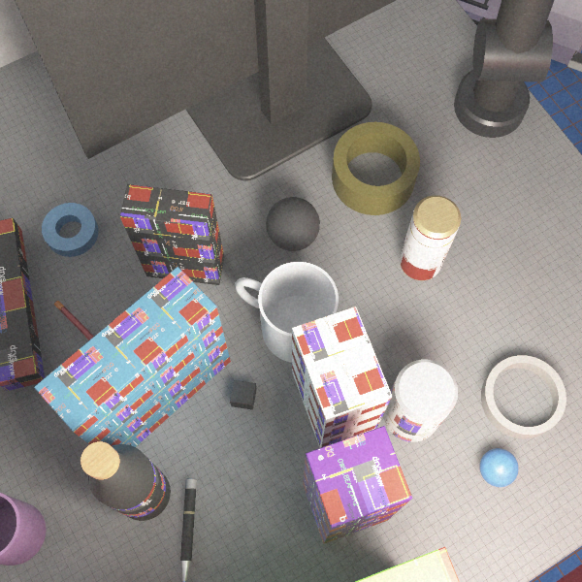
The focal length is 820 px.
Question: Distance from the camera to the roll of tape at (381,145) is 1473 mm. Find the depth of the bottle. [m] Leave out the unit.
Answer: 1.045

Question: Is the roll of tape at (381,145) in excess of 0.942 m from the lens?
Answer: yes

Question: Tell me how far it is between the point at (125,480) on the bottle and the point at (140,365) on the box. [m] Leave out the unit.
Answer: 0.148

